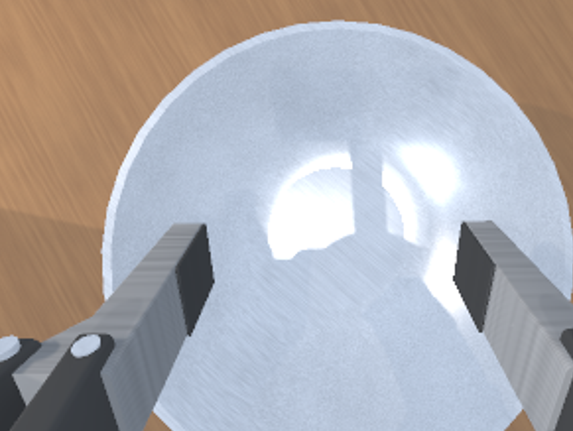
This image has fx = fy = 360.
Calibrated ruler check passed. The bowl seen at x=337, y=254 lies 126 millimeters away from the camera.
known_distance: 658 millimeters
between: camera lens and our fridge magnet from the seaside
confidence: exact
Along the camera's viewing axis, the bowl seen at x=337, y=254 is 126 millimeters out.
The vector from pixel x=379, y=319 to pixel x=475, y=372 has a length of 33 millimeters.
